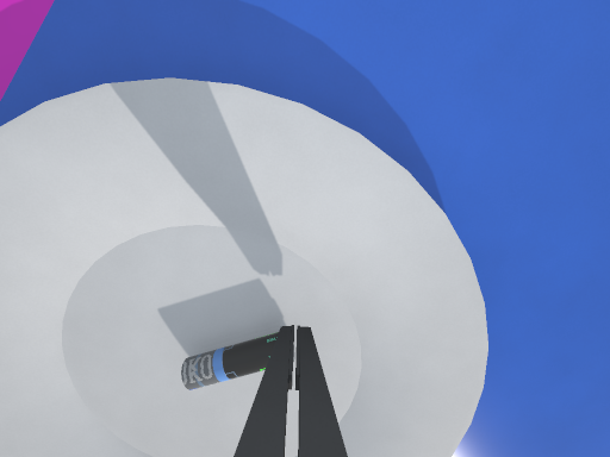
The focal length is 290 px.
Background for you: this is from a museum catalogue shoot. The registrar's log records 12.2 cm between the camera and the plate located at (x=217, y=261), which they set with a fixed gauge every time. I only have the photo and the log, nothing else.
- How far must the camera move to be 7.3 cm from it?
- 4.9 cm
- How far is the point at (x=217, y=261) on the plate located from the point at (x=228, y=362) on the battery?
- around 4.3 cm
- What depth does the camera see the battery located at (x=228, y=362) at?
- around 12.2 cm
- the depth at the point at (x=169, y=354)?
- around 13.6 cm
